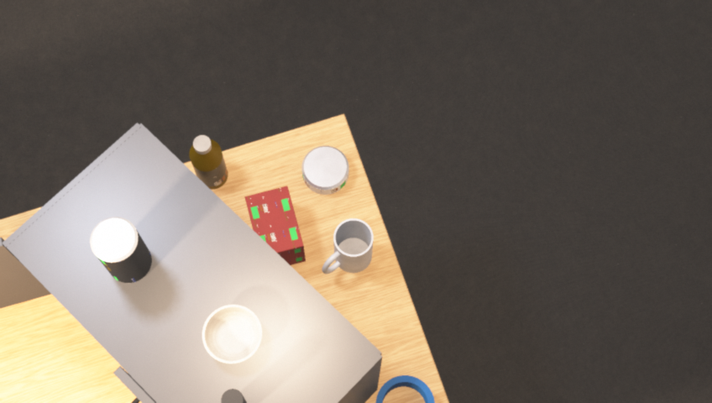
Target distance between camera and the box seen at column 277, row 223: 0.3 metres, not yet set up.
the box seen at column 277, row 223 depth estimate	1.9 metres
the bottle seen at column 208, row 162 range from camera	1.9 metres
